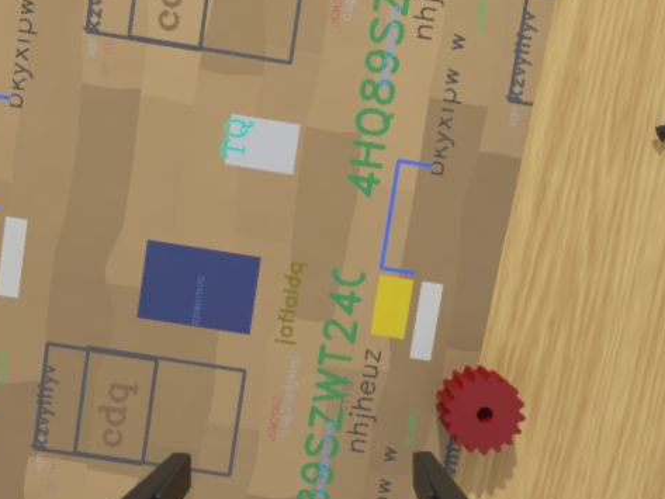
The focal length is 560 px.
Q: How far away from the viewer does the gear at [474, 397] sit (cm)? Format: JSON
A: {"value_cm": 21.7}
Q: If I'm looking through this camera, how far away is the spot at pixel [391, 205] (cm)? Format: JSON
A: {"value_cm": 23.6}
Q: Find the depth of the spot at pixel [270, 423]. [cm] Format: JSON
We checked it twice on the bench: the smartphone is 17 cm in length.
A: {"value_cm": 23.6}
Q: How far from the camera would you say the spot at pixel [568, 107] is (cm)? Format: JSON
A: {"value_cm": 23.5}
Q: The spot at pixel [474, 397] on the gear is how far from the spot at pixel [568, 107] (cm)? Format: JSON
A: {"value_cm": 12.5}
